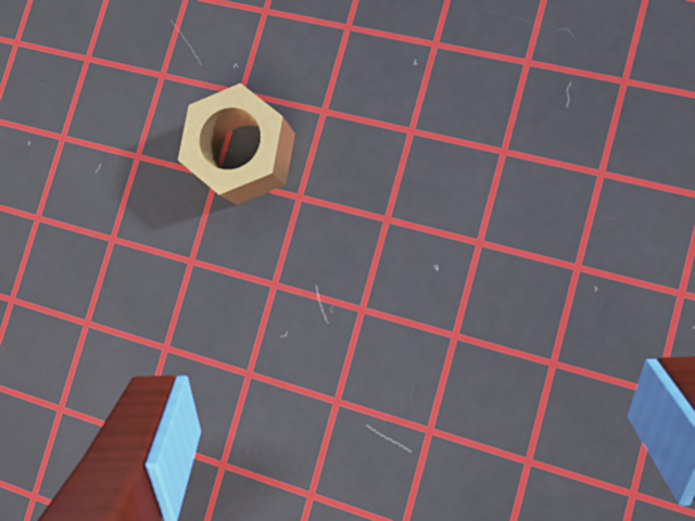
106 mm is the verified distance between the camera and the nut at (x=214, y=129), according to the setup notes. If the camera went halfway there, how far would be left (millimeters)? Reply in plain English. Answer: Going by the figure you gave, it's 53 mm.
